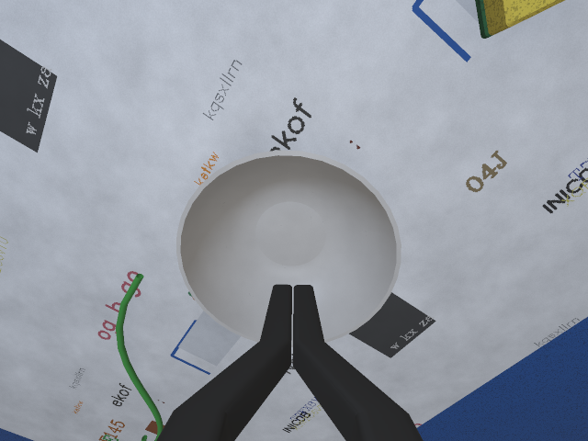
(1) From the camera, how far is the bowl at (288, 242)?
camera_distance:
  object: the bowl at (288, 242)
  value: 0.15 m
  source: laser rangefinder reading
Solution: 0.15 m
